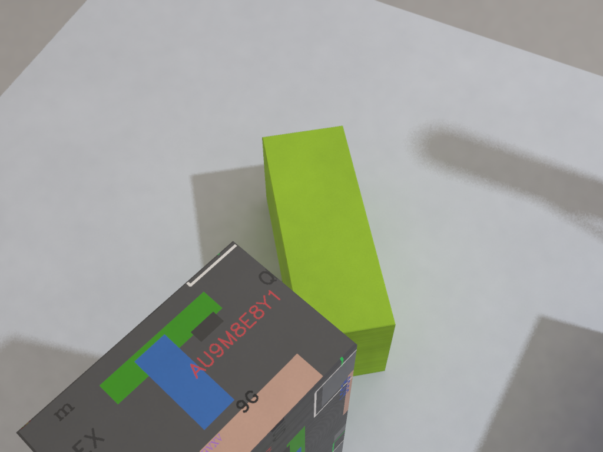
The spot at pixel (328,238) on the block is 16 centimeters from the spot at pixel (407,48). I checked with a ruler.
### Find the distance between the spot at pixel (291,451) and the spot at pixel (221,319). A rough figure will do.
Roughly 5 centimeters

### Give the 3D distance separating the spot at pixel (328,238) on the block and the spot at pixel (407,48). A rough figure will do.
16 centimeters

